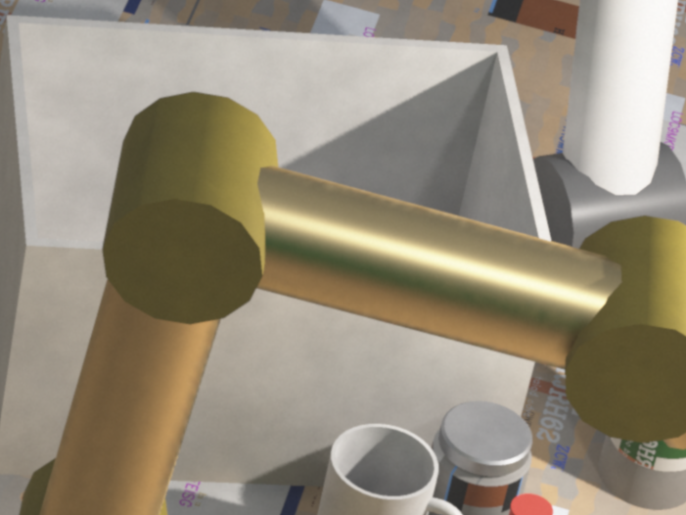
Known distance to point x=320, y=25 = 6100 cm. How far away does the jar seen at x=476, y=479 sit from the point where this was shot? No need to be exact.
297 cm
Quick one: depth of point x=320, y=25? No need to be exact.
I think there's been a mix-up: it looks like 351 cm, not 6100 cm.
